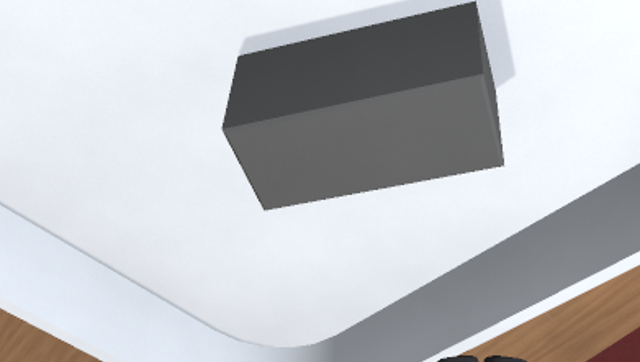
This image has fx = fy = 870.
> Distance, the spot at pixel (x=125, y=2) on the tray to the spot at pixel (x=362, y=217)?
About 10 centimeters.
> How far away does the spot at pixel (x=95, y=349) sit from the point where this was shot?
About 30 centimeters.
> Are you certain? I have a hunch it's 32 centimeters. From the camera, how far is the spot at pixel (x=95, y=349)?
About 30 centimeters.
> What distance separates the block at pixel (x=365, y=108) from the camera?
About 22 centimeters.
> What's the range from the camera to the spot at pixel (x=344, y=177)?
About 24 centimeters.
